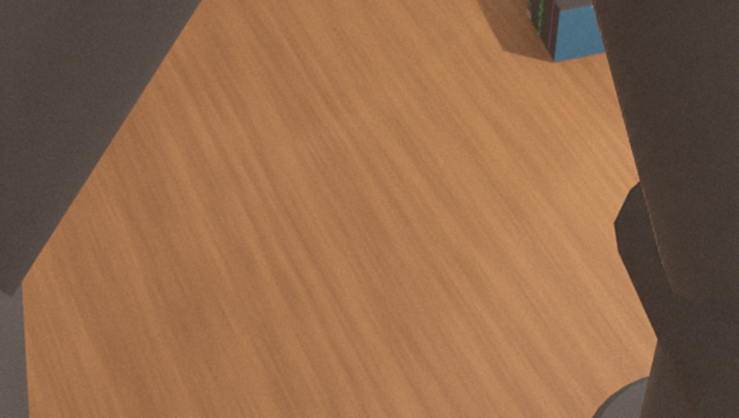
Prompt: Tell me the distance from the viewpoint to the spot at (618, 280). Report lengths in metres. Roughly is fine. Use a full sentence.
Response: The spot at (618, 280) has a depth from the camera of 0.66 metres.

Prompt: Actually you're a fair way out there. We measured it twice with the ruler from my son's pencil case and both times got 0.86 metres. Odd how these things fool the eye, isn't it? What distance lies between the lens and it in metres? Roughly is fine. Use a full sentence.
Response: The spot at (618, 280) sits 0.86 metres from the camera.

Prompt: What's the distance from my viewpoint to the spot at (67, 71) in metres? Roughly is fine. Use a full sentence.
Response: The z-distance from the camera to the spot at (67, 71) is 0.28 metres.

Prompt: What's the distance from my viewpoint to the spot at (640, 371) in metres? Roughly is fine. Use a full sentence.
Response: The spot at (640, 371) sits 0.81 metres from the camera.

